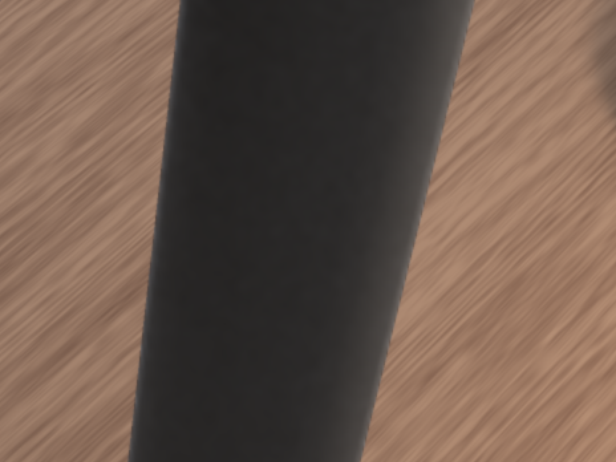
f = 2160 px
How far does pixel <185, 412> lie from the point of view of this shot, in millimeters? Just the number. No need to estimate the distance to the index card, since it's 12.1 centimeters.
524

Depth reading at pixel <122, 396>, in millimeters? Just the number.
1009

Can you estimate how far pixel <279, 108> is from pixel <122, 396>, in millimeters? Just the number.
586

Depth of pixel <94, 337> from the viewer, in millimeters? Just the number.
1030

